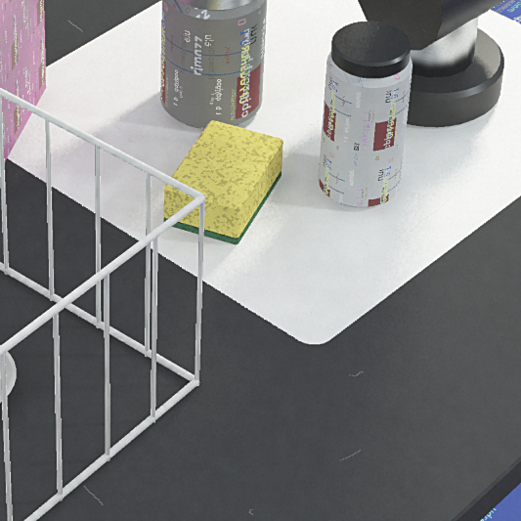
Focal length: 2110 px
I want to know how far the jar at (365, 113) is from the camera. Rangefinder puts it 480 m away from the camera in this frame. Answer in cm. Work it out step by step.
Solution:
480 m can't be right, so I'll go by the picture.
Real size ≈ 6.5 cm
Edges: (322, 110), (407, 117)
Size in the image = √((407 - 322)² + (117 - 110)²) = 85 px
Depth = focal length × real size / size in the image = 2110 × 6.5 / 85 = 161.4 cm
